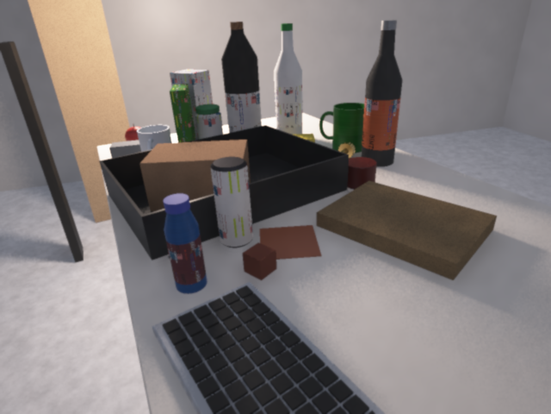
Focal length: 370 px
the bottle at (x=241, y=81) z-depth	88.5cm
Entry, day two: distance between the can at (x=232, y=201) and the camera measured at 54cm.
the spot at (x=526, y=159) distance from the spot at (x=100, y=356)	336.1cm
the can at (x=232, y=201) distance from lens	54cm
